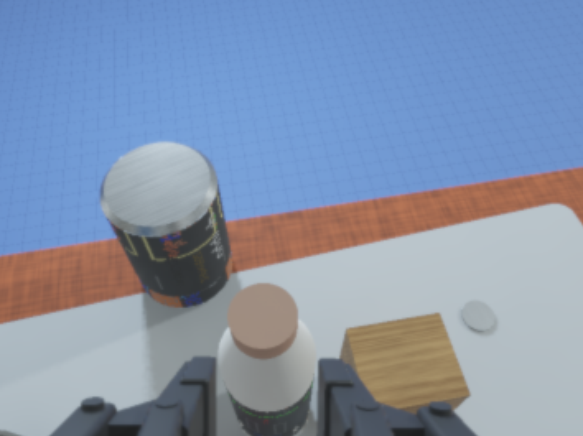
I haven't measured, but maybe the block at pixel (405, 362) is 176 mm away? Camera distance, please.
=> ~292 mm
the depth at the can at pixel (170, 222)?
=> ~298 mm
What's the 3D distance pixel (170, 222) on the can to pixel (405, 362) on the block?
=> ~158 mm
